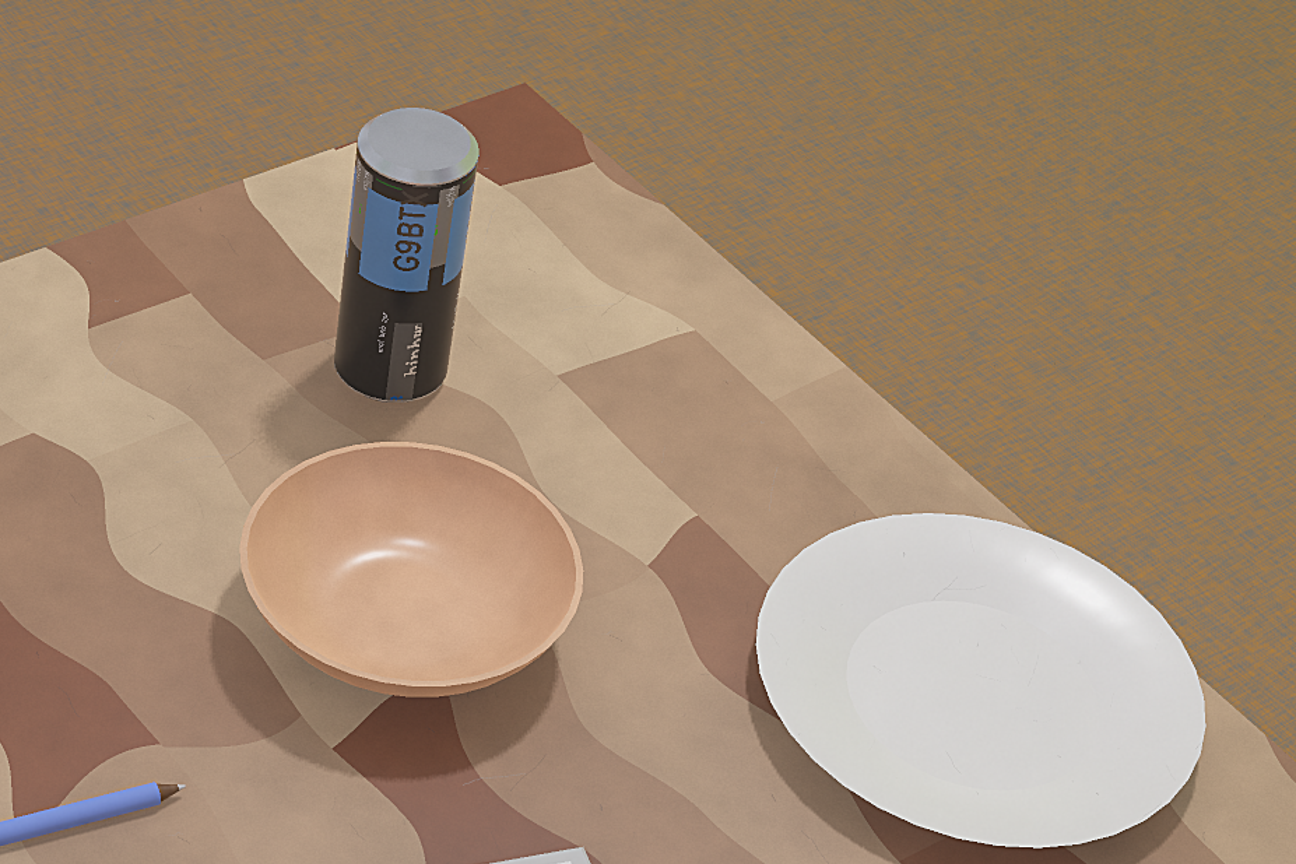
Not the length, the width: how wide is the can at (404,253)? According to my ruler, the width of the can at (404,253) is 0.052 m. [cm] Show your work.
Physical size = 5.2 cm (your figure)
No estimate is needed, so the answer is 5.2 cm.
